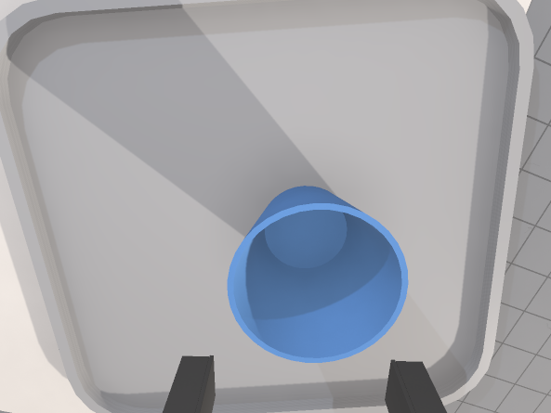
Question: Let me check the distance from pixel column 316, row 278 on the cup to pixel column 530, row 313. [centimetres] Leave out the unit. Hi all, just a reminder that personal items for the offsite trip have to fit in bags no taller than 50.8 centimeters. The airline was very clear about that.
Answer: 16.7

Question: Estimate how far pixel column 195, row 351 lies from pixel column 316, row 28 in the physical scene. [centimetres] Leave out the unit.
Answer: 23.3

